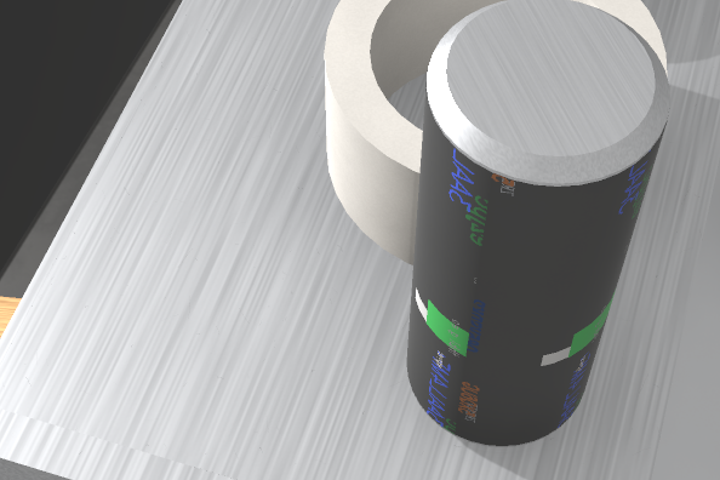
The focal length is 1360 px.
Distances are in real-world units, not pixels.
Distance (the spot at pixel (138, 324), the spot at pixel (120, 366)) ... 1.5 centimeters
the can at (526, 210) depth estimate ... 28.8 centimeters
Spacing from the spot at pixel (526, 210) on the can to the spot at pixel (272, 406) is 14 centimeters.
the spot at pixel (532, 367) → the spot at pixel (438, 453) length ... 5.7 centimeters
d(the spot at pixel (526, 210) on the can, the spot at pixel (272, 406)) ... 14 centimeters
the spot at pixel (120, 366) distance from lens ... 41.8 centimeters
